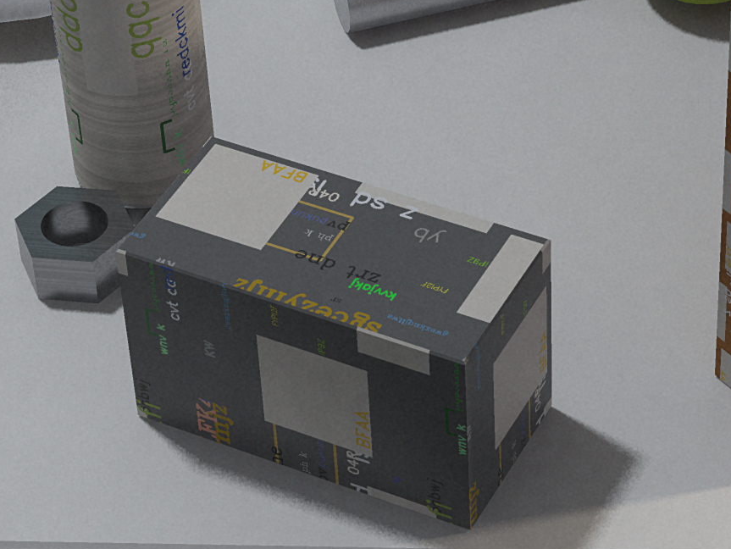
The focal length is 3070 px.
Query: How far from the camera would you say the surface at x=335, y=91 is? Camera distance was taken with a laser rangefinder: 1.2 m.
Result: 1.2 m, as you mentioned.
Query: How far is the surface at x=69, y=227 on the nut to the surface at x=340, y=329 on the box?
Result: 0.18 m
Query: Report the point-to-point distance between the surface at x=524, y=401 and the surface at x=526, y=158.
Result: 0.153 m
